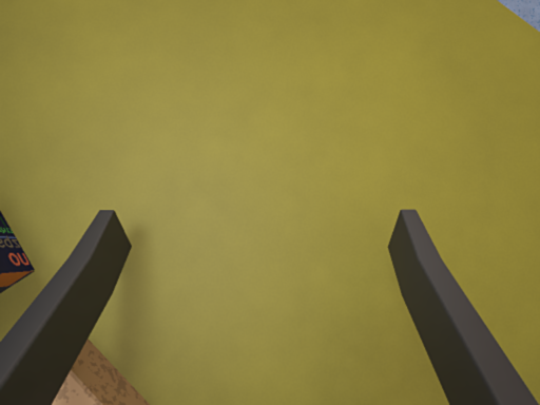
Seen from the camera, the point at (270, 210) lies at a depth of 14.9 centimetres.
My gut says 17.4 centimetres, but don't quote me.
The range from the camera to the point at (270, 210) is 14.9 centimetres.
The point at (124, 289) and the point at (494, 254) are 15.8 centimetres apart.
